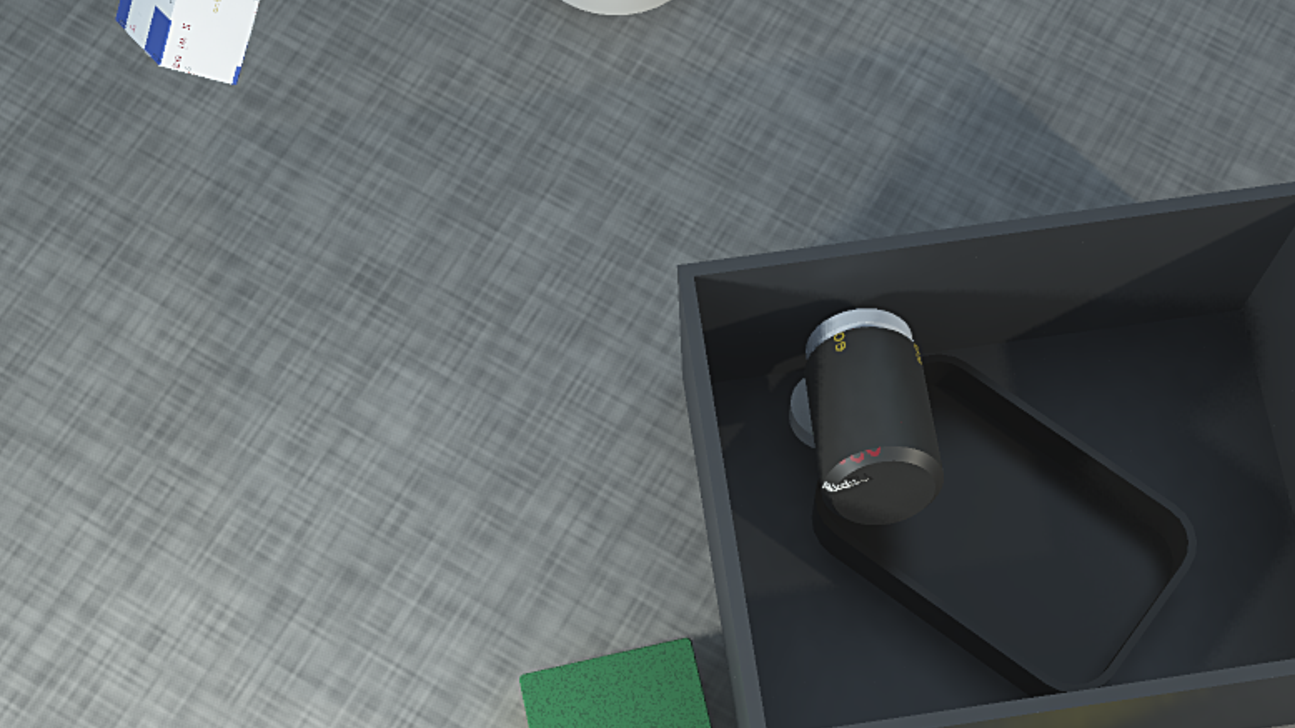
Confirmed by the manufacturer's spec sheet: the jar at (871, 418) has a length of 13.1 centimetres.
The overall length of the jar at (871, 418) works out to 13.1 centimetres.
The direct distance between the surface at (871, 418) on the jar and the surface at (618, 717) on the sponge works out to 24 centimetres.
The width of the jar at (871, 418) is 7 centimetres.
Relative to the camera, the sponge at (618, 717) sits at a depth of 110.5 centimetres.
